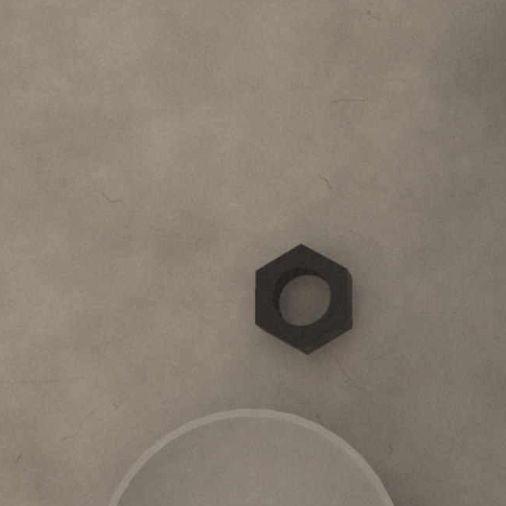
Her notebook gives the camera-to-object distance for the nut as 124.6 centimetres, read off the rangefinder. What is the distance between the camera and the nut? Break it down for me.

Distance ≈ 124.6 cm (given)
So the depth is 124.6 cm.
